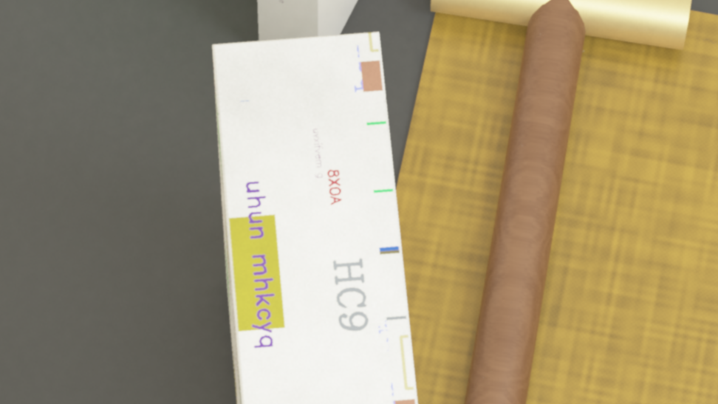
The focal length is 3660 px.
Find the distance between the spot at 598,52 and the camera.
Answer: 1.58 m
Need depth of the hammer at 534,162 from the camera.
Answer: 1.53 m
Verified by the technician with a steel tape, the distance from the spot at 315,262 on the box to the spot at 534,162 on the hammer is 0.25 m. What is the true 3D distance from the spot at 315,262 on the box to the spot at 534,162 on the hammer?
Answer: 0.25 m
